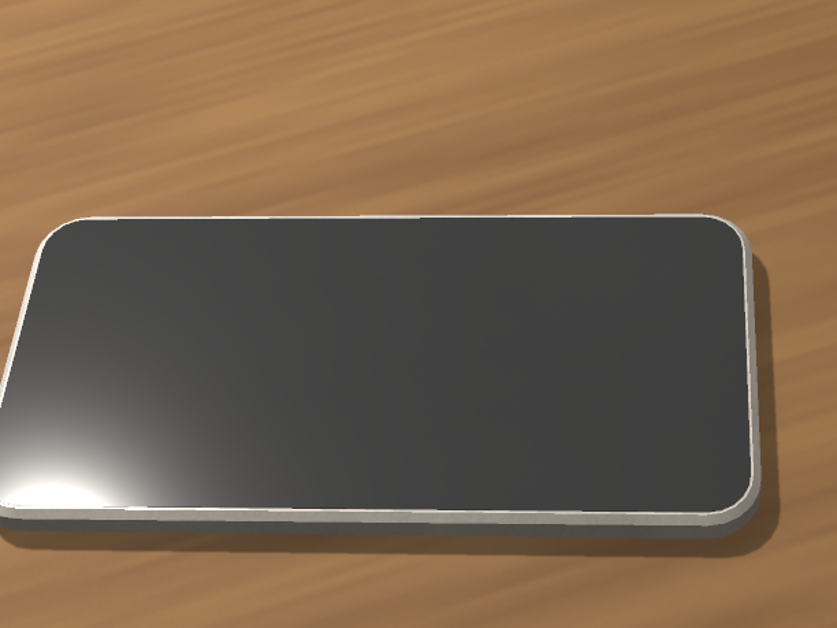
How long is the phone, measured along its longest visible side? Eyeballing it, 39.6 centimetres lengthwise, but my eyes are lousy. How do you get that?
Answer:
Depth ≈ 39.4 cm
Edges: (3, 376), (756, 376)
Size in pixels = 756 − 3 = 753 px
Focal length ≈ 1920 px
True size = depth × size in pixels ÷ focal length = 39.4 × 753 ÷ 1920 = 15.5 cm
